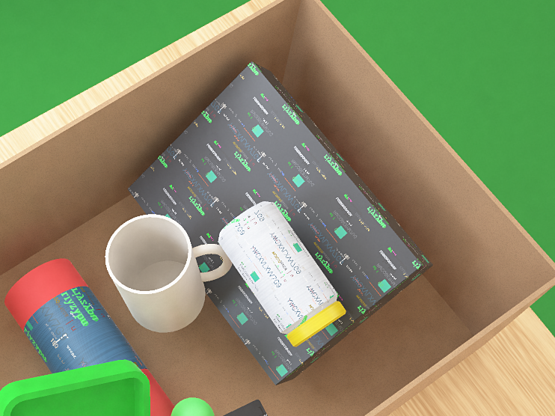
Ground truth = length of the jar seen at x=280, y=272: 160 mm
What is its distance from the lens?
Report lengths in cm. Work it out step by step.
Real size = 16.0 cm (your figure)
Edges: (241, 214), (320, 329)
Apparent size = √((320 − 241)² + (329 − 214)²) = 140 px
Focal length ≈ 890 px
Depth = focal length × real size / apparent size = 890 × 16.0 / 140 = 101.7 cm
